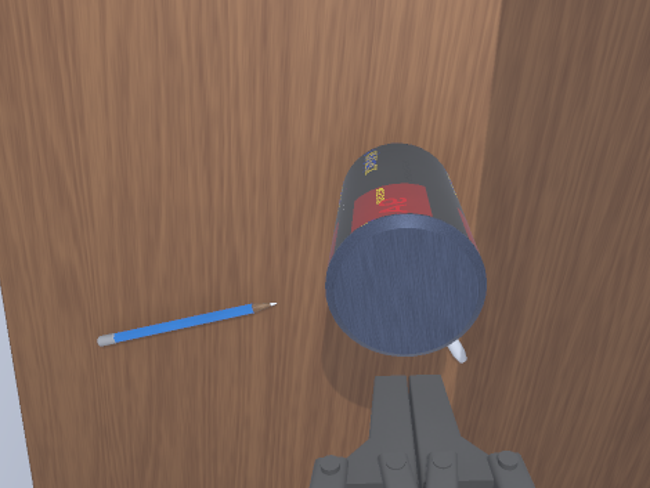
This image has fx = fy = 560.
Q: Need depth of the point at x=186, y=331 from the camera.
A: 386 millimeters.
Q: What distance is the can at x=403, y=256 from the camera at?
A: 215 millimeters.
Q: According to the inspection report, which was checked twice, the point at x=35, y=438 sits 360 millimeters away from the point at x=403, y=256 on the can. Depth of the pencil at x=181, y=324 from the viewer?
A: 376 millimeters.
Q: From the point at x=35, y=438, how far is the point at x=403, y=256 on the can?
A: 360 millimeters.
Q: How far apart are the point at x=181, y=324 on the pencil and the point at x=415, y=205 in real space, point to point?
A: 213 millimeters.
